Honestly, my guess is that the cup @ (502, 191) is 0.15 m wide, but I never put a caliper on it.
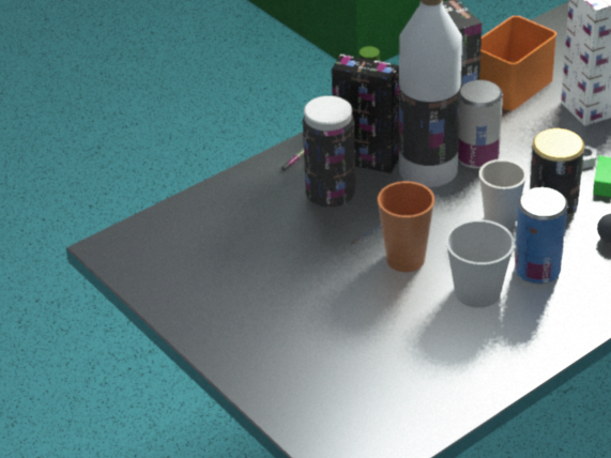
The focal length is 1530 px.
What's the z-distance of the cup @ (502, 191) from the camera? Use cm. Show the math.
Real size ≈ 5.5 cm
Endpoints: (481, 188), (519, 197)
Apparent size = √((519 - 481)² + (197 - 188)²) = 39 px
Distance = focal length × real size / apparent size = 1530 × 5.5 / 39 = 215.8 cm
